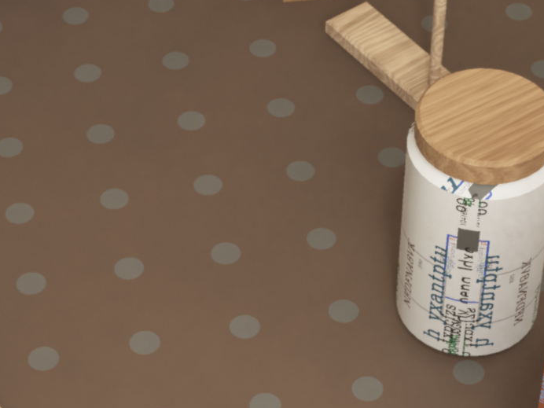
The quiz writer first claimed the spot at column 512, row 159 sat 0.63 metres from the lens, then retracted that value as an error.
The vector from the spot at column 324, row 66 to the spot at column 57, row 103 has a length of 0.154 metres.
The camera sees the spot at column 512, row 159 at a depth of 0.872 metres.
